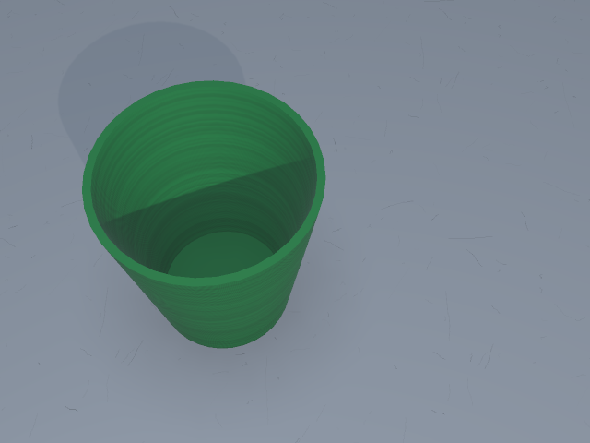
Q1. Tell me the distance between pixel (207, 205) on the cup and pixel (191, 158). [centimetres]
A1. 3.3cm

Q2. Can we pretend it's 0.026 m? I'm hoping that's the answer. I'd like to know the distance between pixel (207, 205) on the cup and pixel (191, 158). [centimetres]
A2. 3.3cm

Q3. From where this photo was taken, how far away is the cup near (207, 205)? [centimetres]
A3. 33.6cm

